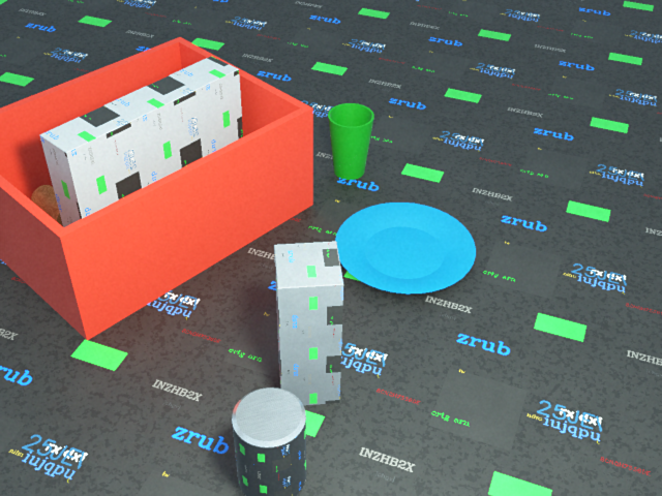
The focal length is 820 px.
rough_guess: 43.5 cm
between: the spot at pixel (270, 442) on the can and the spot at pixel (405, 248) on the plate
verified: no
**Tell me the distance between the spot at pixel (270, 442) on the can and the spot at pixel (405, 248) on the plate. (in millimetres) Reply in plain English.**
Straight-line distance, the spot at pixel (270, 442) on the can to the spot at pixel (405, 248) on the plate: 457 millimeters.

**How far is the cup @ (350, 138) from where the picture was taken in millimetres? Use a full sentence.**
The z-distance from the camera to the cup @ (350, 138) is 1250 millimeters.

